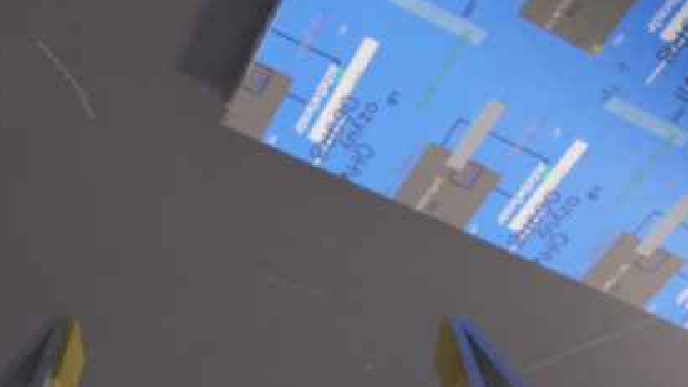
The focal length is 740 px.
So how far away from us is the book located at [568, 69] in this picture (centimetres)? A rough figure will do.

The book located at [568, 69] has a depth from the camera of 20 cm.

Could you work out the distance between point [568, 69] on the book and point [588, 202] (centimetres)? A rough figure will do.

The straight-line distance between point [568, 69] on the book and point [588, 202] is 4 cm.

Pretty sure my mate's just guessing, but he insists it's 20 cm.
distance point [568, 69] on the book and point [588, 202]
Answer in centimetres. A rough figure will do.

The Euclidean distance from point [568, 69] on the book to point [588, 202] measures 4 cm.

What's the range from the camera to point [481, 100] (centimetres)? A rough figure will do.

Measured from the camera, point [481, 100] is 20 cm away.

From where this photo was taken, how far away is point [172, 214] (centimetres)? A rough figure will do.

The distance from the camera to point [172, 214] is 23 cm.

